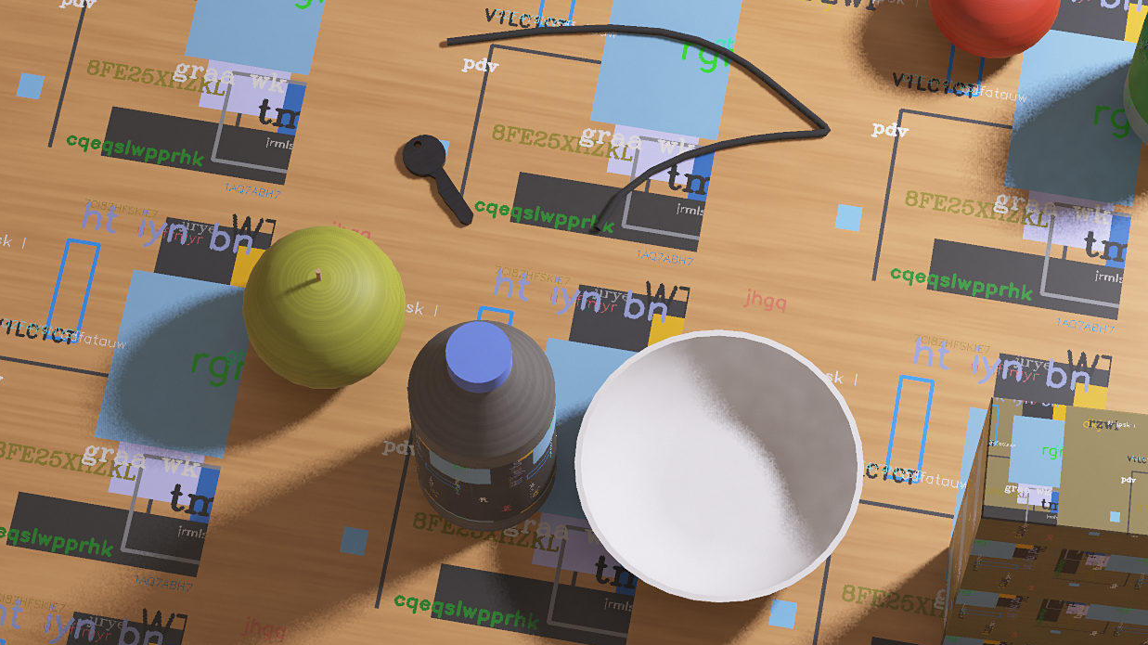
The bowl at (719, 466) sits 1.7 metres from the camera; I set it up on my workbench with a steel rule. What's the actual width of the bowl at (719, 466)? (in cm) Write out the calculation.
Distance from the camera ≈ 170.0 cm (given)
Opposite edges: (590, 405), (849, 526)
Apparent span = √((849 − 590)² + (526 − 405)²) = 286 px
Focal length ≈ 3800 px
Physical span = distance from the camera × apparent span / focal length = 170.0 × 286 / 3800 = 12.8 cm
